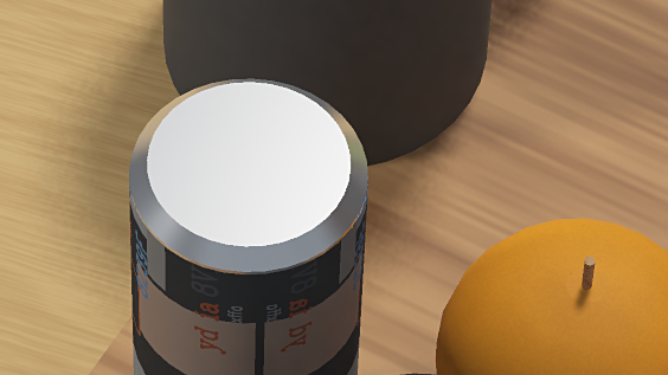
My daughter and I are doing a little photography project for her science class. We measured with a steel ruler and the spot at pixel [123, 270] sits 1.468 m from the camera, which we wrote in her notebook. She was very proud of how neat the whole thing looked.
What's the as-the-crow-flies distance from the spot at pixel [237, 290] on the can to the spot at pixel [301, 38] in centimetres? 19.6
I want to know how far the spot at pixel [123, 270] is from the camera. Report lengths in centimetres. 146.8
